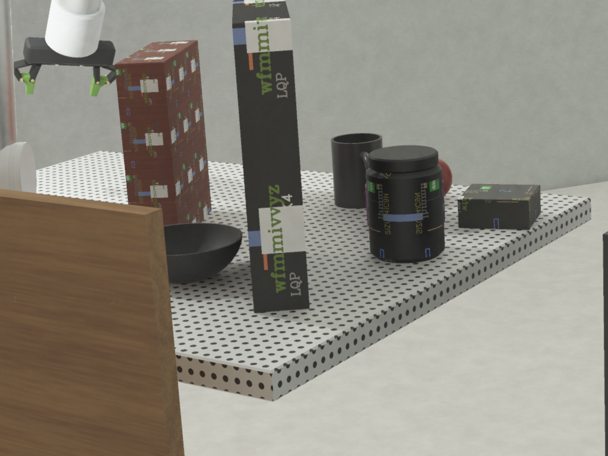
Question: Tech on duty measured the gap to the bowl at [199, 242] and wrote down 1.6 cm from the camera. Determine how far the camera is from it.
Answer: About 1.6 metres, going by the photo. Is 1.6 cm a typo?

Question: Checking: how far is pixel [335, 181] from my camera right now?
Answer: 1.8 metres

